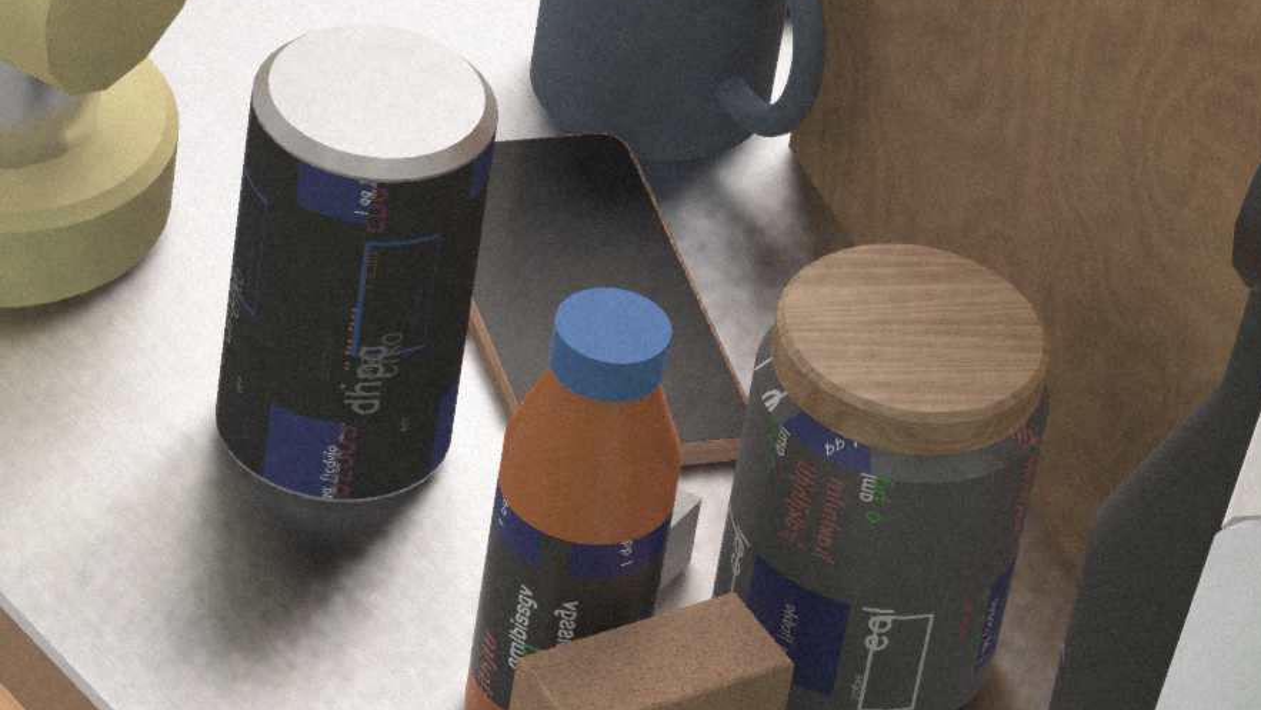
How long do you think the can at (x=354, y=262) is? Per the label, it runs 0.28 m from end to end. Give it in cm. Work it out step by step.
True size = 28.0 cm (from the question)
No estimate is needed, so the answer is 28.0 cm.
